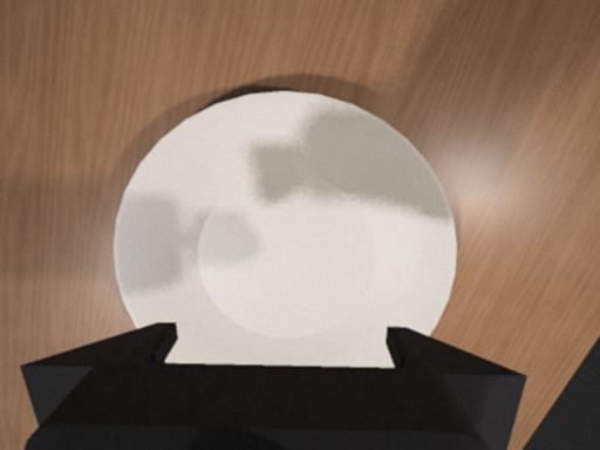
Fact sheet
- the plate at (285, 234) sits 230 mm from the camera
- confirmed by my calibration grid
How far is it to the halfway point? That comes to 115 mm.
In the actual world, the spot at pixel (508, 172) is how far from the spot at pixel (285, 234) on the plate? I get 166 mm.
